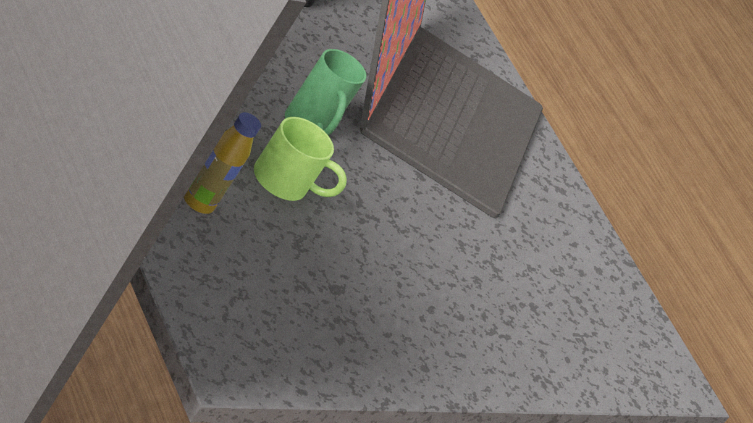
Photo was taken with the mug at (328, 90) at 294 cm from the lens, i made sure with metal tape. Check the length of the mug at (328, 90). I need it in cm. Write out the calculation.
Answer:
Depth ~ 294.0 cm, as given
Endpoints: (309, 120), (351, 56)
Span in the image = sqrt((351 - 309)**2 + (120 - 56)**2) = 77 px
Focal length ~ 2210 px
True span = depth * span in the image / focal length = 294.0 * 77 / 2210 = 10.2 cm
